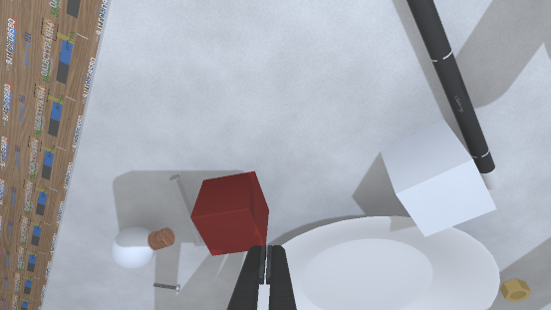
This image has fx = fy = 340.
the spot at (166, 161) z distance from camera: 19.8 centimeters.
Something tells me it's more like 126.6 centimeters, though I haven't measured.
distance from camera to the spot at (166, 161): 19.8 centimeters.
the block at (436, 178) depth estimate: 15 centimeters.
